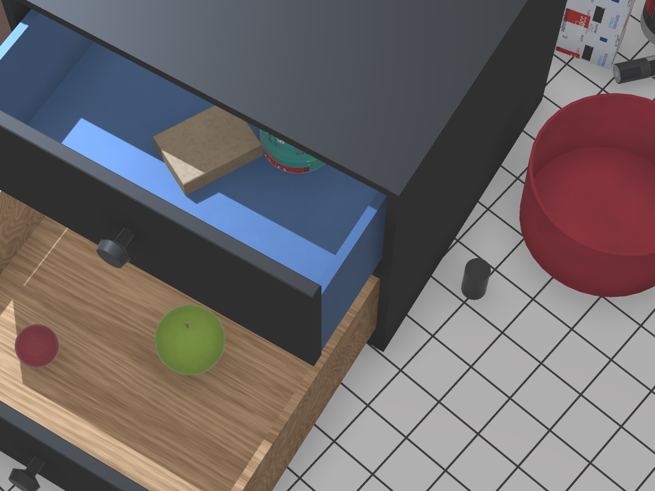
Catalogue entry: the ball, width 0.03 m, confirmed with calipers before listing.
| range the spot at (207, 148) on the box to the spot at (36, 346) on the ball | 0.19 m |
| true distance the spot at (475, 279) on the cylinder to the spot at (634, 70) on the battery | 0.23 m |
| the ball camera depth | 1.02 m |
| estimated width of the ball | 0.03 m |
